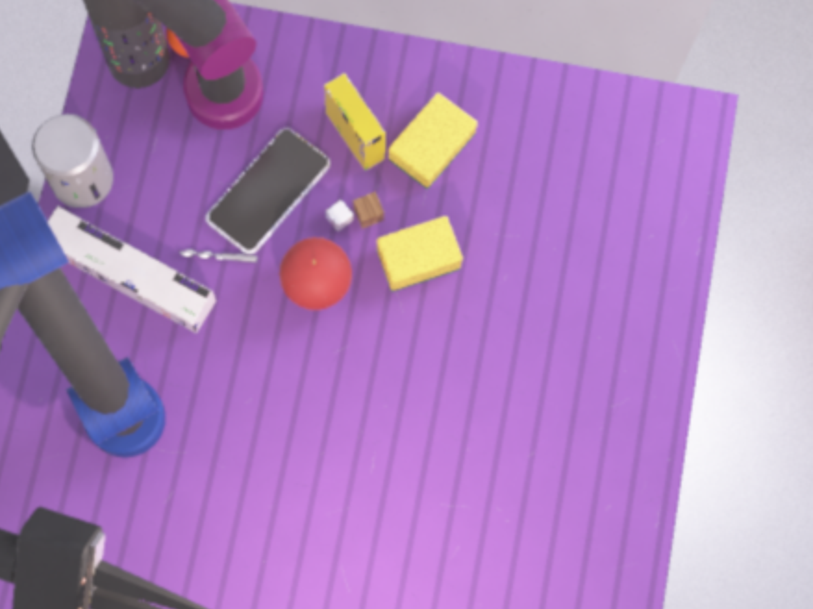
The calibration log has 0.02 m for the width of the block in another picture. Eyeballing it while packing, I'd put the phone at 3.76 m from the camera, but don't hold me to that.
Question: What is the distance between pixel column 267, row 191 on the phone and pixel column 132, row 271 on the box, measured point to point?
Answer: 0.19 m.

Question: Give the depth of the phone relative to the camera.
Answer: 1.76 m.

